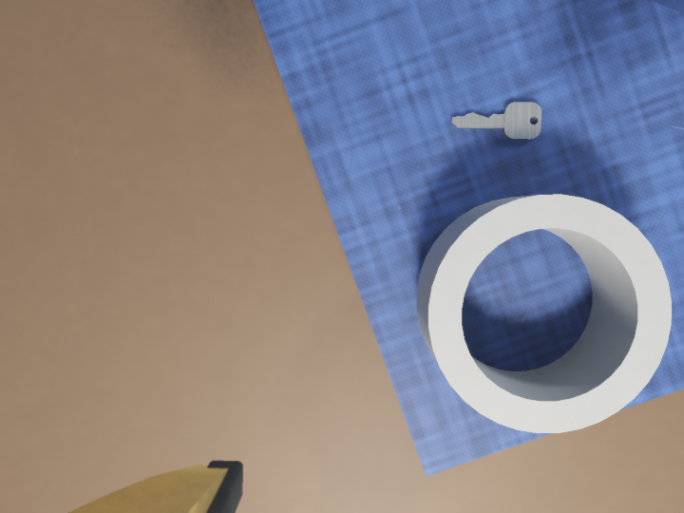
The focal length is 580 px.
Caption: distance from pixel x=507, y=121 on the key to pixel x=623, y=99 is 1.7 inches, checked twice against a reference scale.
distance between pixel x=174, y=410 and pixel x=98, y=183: 3.6 inches.
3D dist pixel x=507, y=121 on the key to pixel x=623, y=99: 1.7 inches.
